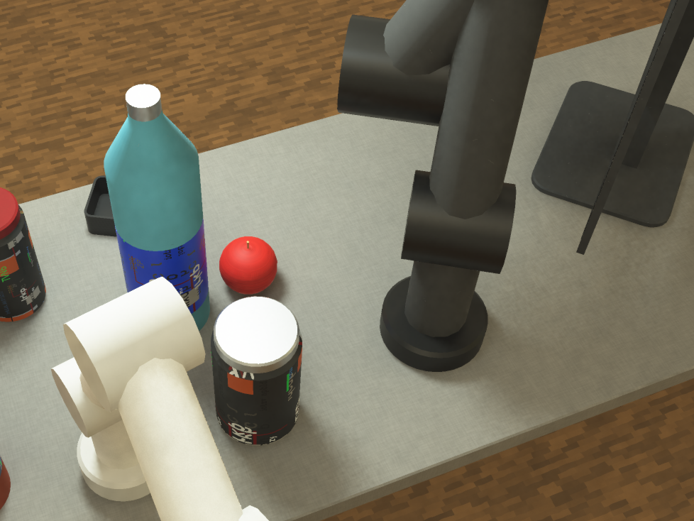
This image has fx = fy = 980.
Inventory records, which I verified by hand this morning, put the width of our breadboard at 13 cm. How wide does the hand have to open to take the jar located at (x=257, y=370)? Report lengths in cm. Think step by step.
Distance from the camera ≈ 91.2 cm
Edge pixels: (213, 371), (300, 371)
Apparent size = 300 - 213 = 87 px
Real size = distance from the camera · apparent size / focal length = 91.2 · 87 / 980 = 8.1 cm
